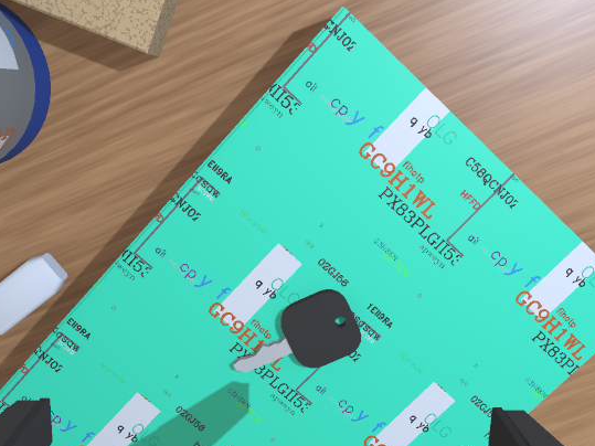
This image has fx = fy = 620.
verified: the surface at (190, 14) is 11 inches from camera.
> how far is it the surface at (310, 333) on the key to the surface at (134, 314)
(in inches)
3.1 inches.
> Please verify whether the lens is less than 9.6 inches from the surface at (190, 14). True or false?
False.
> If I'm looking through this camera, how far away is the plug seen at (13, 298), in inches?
11.6 inches.
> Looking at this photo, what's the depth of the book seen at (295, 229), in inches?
10.5 inches.
